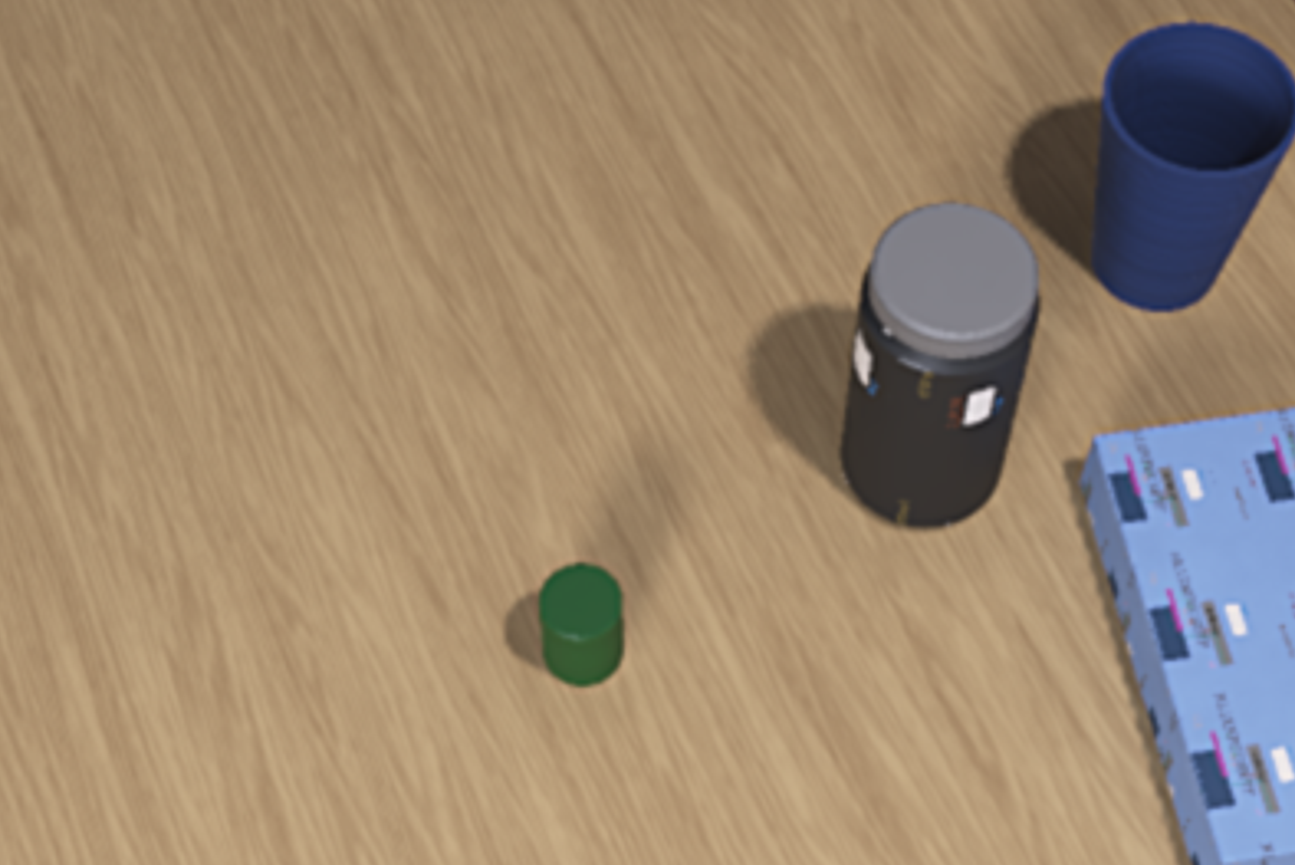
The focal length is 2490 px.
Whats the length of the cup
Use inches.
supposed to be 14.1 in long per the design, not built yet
about 4.5 in
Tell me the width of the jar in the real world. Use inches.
about 2.4 in
